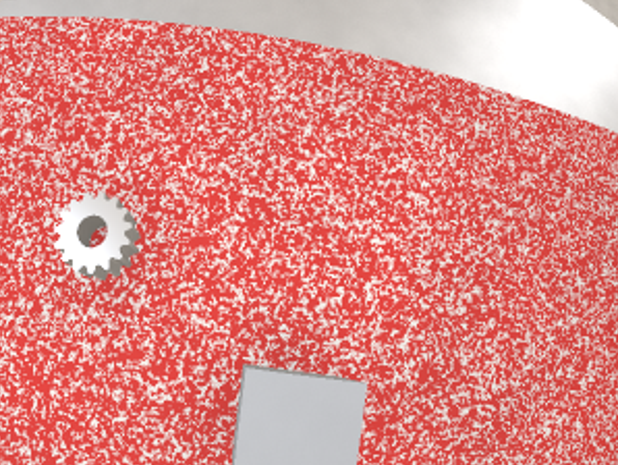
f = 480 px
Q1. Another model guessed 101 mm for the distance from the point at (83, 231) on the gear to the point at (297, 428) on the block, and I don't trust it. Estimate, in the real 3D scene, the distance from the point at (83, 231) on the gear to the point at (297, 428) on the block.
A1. 120 mm

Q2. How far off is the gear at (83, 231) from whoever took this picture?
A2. 191 mm

